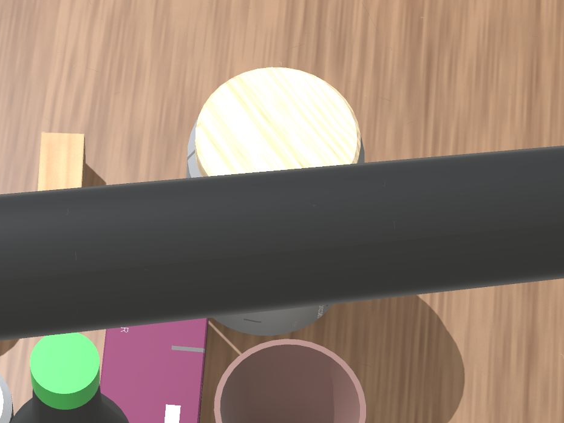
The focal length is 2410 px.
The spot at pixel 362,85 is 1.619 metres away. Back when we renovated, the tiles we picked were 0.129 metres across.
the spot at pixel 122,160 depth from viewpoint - 1.582 metres
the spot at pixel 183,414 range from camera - 1.435 metres
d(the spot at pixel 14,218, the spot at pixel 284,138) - 0.524 metres
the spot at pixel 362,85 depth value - 1.619 metres
